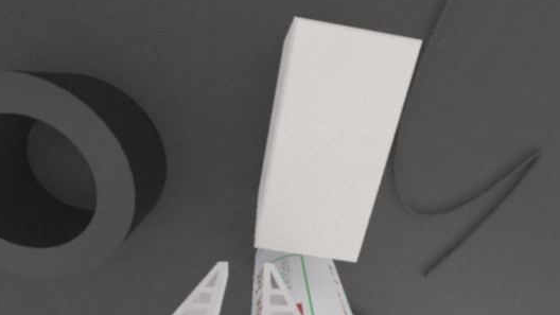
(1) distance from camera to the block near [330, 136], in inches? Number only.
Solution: 4.6
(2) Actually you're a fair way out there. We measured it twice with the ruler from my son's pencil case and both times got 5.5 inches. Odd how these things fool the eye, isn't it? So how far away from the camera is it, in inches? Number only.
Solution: 5.5
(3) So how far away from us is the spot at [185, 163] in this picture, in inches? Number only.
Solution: 8.9
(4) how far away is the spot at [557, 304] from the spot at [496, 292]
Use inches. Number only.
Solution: 2.5
